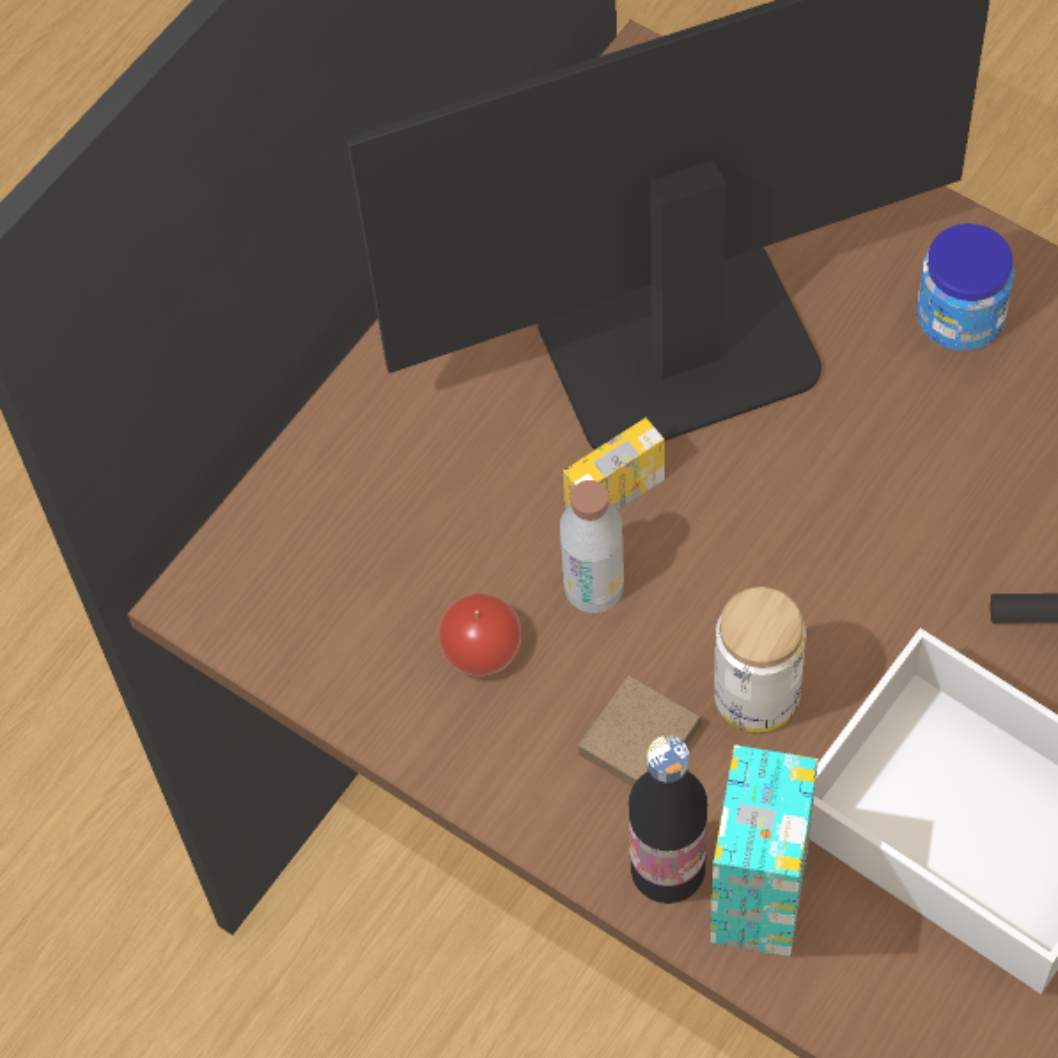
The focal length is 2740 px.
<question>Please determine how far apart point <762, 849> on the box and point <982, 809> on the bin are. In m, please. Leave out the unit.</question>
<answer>0.27</answer>
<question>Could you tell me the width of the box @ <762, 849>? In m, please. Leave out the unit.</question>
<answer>0.07</answer>
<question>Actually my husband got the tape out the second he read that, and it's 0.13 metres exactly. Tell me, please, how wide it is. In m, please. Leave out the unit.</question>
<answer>0.13</answer>
